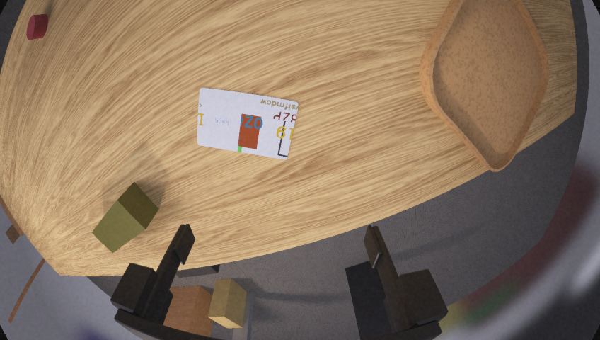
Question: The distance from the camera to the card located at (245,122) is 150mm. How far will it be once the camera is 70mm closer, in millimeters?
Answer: 80mm

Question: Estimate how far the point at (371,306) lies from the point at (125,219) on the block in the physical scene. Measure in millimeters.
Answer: ~1385mm

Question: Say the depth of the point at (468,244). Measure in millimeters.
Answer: ~1478mm

